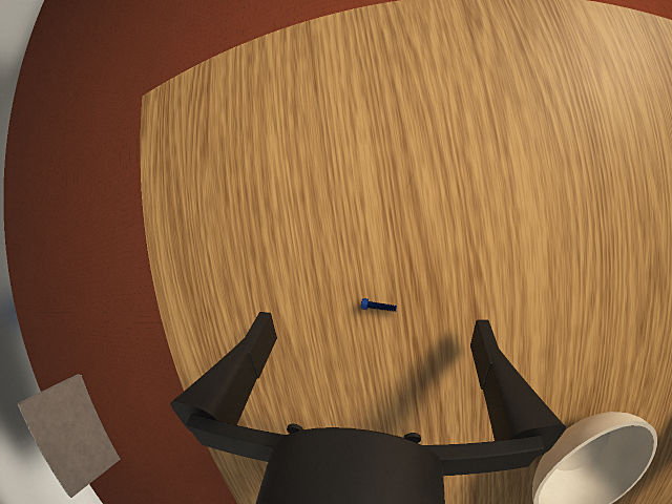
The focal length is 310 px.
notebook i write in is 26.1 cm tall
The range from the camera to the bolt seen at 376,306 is 16 cm.
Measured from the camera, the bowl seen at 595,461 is 12.7 cm away.
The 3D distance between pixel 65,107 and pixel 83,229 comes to 107.8 cm.
